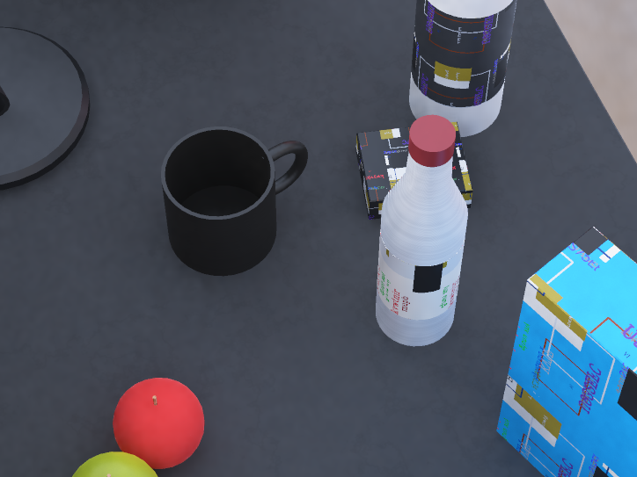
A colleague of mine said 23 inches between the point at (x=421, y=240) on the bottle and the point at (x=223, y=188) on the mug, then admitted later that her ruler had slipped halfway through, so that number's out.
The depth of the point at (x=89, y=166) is 54 inches.
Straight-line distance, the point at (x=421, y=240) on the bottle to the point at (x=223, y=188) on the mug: 10 inches.
